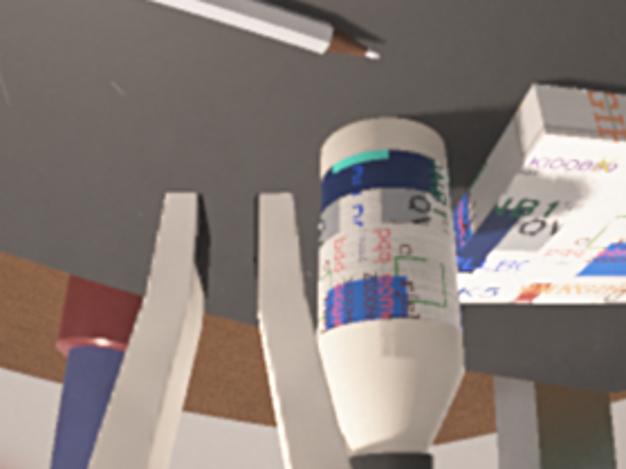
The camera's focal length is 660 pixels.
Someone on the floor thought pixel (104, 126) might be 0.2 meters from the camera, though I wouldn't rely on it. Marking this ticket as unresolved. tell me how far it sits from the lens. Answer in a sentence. Pixel (104, 126) has a depth from the camera of 0.265 meters.
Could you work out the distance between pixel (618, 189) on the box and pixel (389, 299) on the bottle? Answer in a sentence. In the real scene, pixel (618, 189) on the box and pixel (389, 299) on the bottle are separated by 0.116 meters, point to point.
